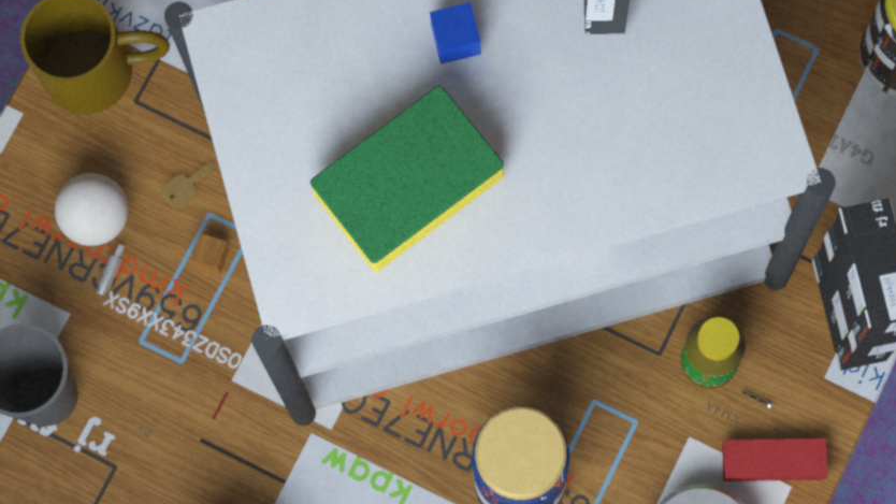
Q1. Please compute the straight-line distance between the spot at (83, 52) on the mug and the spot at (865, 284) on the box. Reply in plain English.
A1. Straight line: 0.66m.

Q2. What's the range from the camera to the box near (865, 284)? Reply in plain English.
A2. The box near (865, 284) sits about 1.74m away.

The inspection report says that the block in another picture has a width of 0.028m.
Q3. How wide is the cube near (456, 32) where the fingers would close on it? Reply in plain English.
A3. 0.03m, roughly.

